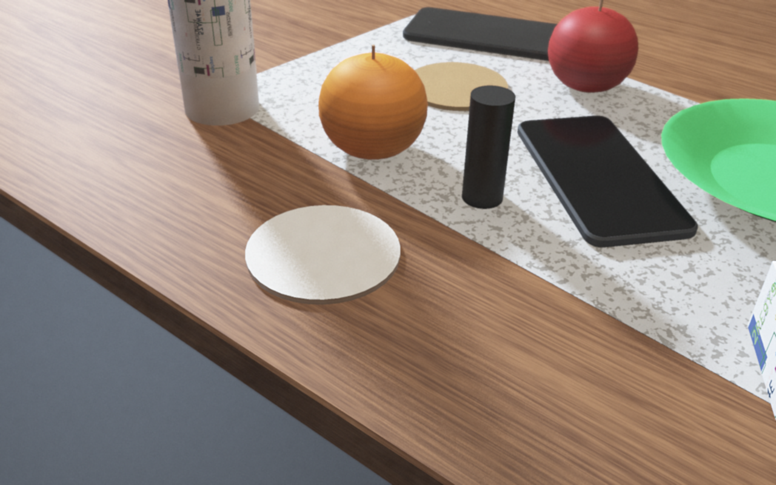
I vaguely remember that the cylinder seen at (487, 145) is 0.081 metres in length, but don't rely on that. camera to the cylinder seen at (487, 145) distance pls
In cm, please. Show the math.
Actual span ≈ 8.1 cm
Edges: (479, 208), (494, 85)
Apparent span = √((494 − 479)² + (208 − 85)²) = 124 px
Focal length ≈ 790 px
Distance from the camera = focal length × actual span ÷ apparent span = 790 × 8.1 ÷ 124 = 51.6 cm
